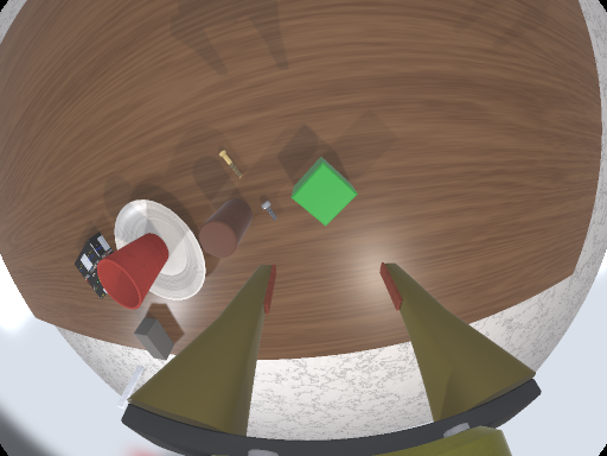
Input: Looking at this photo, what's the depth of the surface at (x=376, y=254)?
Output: 26.8 cm.
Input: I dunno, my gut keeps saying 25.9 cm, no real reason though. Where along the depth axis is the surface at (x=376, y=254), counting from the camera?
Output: 26.8 cm.
